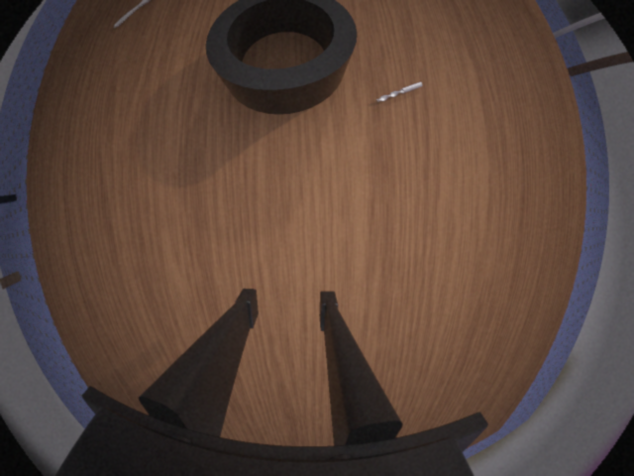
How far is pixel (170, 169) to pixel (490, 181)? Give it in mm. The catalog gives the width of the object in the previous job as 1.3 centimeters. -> 319
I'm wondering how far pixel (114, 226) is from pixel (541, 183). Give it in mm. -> 527
